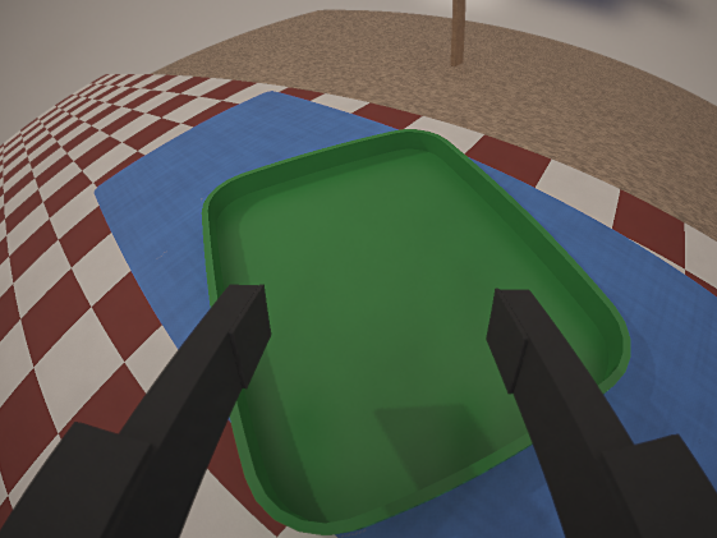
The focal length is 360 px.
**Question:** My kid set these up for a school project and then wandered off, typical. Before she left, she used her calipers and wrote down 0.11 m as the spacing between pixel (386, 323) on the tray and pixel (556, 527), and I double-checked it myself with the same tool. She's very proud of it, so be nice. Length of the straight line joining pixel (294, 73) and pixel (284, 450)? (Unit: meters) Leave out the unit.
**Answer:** 2.8

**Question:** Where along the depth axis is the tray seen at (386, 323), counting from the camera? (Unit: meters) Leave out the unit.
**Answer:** 0.16

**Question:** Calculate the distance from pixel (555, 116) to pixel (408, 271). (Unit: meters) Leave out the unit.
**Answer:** 2.09

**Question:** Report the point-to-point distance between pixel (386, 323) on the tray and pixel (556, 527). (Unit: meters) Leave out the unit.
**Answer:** 0.11

